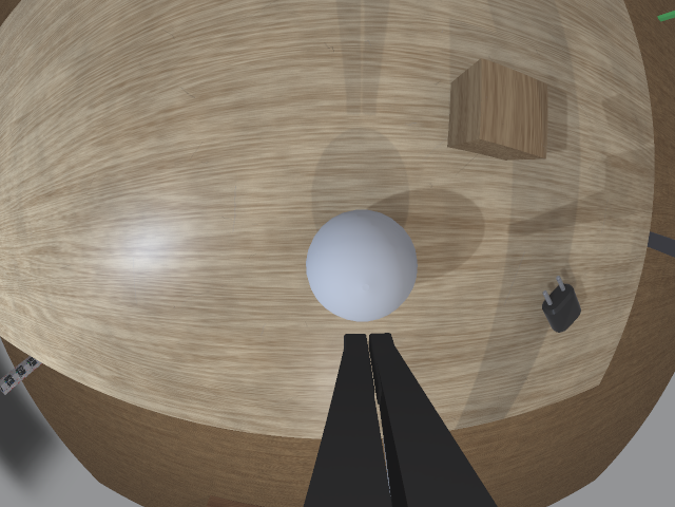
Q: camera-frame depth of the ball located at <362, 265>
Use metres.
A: 0.13
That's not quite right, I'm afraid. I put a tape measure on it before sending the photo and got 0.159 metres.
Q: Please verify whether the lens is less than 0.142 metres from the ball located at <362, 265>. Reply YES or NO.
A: NO
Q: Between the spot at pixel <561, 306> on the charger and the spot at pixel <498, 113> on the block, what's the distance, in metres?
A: 0.215
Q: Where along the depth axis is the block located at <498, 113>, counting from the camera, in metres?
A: 0.146
